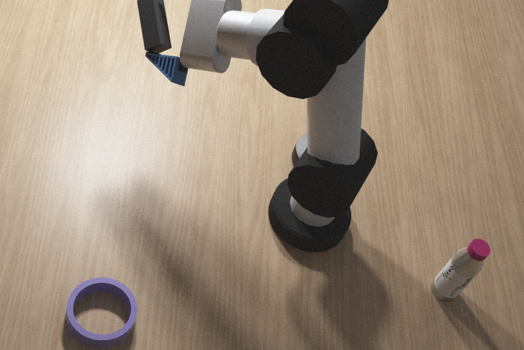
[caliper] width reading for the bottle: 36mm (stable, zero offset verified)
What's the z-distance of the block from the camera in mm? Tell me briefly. It's 938mm away.
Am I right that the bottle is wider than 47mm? no
